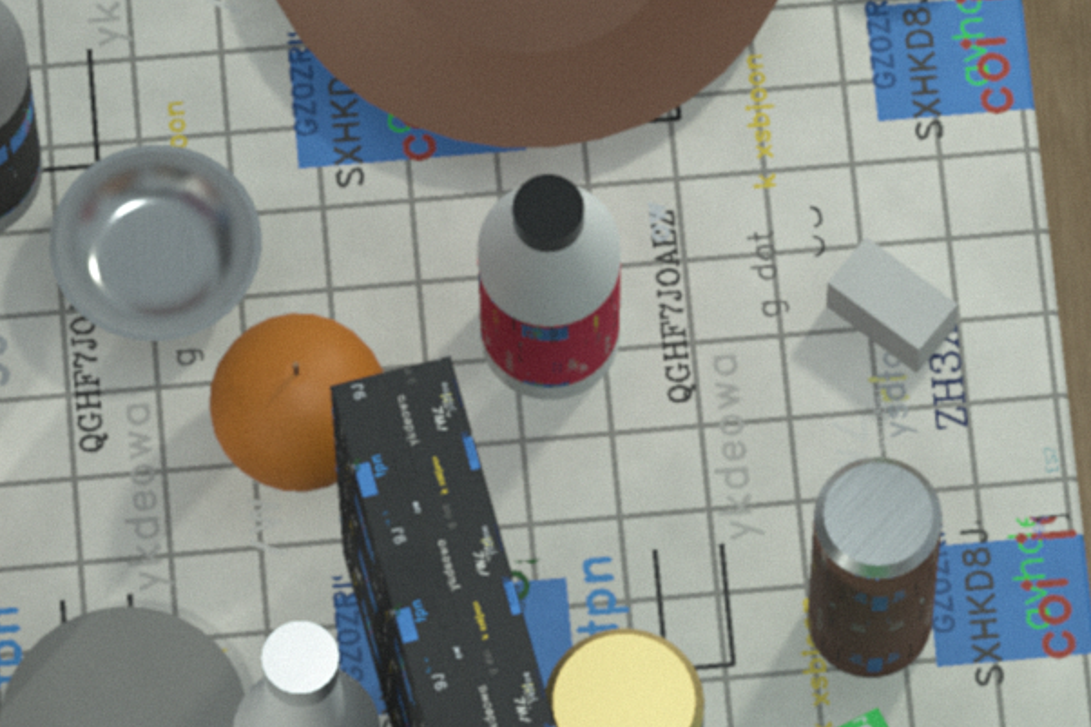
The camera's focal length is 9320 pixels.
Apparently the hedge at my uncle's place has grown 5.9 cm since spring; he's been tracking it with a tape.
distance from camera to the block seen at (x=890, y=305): 399 cm.
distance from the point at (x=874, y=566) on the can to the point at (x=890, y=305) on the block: 19 cm.
